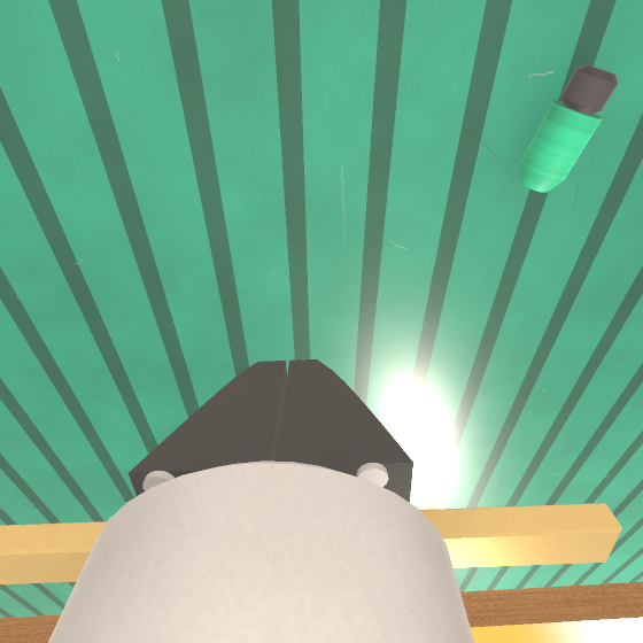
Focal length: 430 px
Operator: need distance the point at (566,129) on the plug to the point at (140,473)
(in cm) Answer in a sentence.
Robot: It comes to 18.2 cm.
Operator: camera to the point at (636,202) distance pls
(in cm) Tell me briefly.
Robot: About 20.6 cm.
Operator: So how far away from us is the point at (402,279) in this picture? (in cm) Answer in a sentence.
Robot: I'd estimate 22.9 cm.
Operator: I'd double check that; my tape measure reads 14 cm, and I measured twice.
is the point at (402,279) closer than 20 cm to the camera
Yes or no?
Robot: yes
